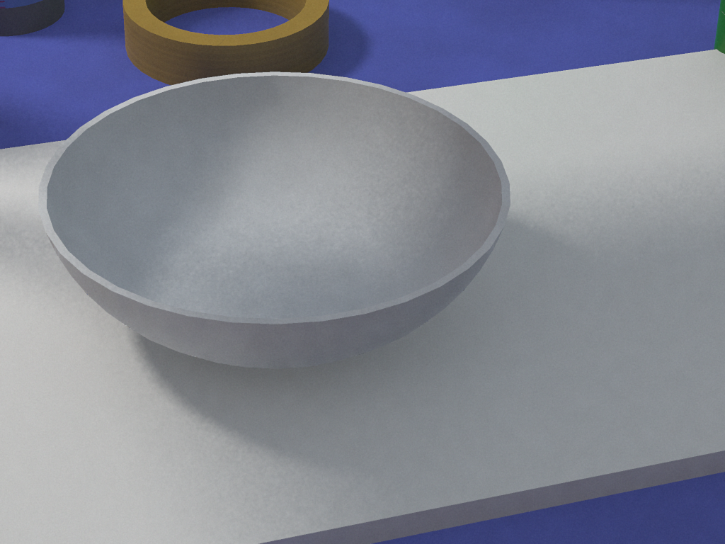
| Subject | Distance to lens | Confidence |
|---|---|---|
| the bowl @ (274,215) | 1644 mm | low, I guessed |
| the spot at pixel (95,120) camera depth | 711 mm |
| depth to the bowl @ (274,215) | 739 mm |
